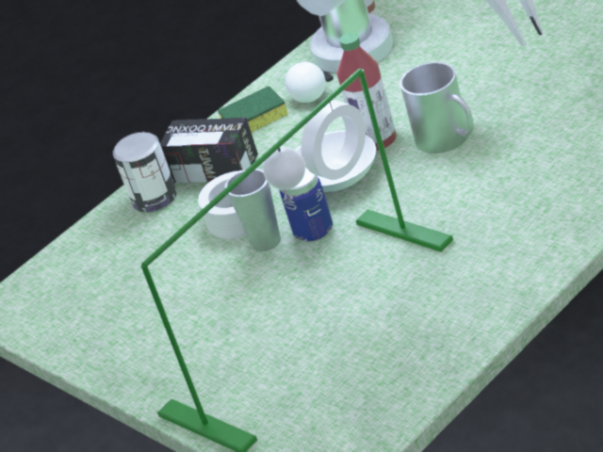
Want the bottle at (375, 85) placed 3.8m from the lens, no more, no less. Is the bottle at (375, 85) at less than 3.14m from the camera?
Yes.
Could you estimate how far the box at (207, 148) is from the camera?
2.77m.
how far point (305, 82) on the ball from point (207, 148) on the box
0.22m.
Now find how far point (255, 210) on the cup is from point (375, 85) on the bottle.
0.29m.
